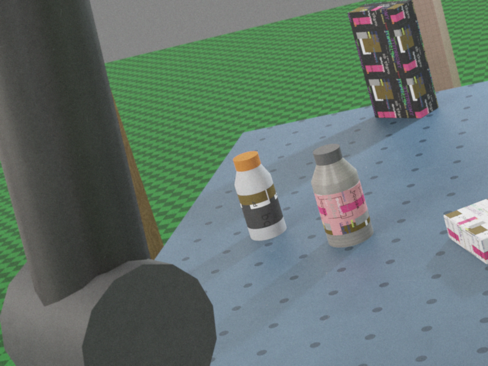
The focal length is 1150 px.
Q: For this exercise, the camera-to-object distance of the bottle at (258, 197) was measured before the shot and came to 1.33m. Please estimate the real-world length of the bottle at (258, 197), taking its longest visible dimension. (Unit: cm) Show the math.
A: Depth = 133.0 cm (as stated)
Endpoints: (244, 153), (270, 238)
Size in pixels = √((270 − 244)² + (238 − 153)²) = 89 px
Actual size = depth × size in pixels / focal length = 133.0 × 89 / 1150 = 10.3 cm
